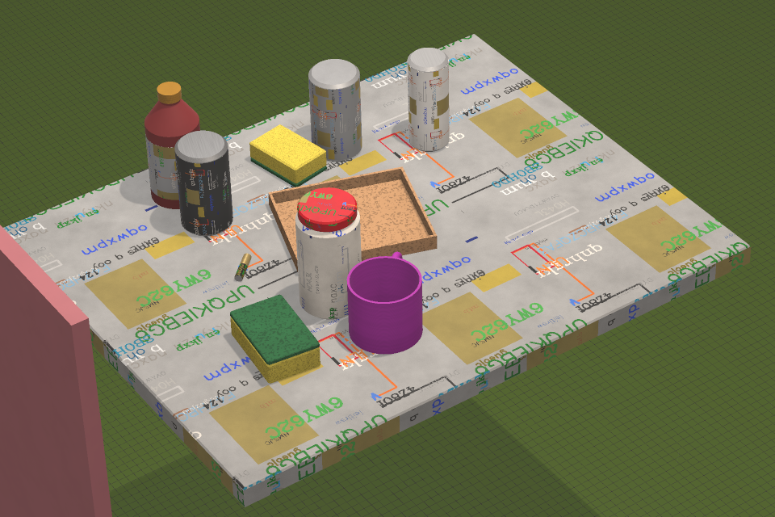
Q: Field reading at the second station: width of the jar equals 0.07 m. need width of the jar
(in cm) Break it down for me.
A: Actual span ≈ 7.0 cm (your figure)
Answer: 7.0 cm
